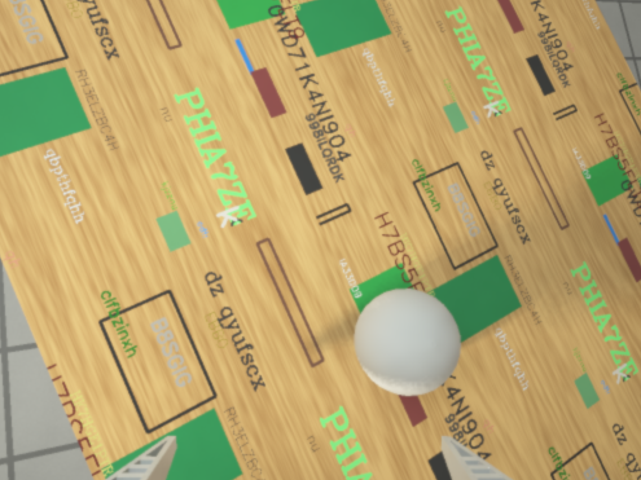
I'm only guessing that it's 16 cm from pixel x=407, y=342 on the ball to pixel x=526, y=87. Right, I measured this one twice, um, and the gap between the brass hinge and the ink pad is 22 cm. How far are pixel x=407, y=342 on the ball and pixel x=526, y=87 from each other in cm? 18.7
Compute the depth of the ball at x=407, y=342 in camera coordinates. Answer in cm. 19.4
